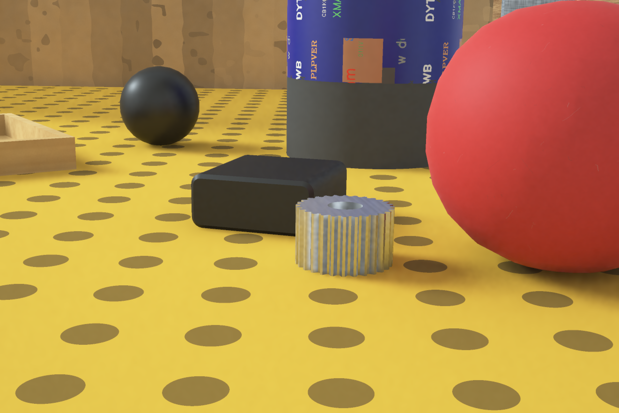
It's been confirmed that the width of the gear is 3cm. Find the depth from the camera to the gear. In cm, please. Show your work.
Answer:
True size ≈ 3.0 cm (your figure)
Opposite edges: (295, 235), (393, 236)
Size in pixels = √((393 - 295)² + (236 - 235)²) = 98 px
Focal length ≈ 800 px
Depth = focal length × true size / size in pixels = 800 × 3.0 / 98 = 24.5 cm
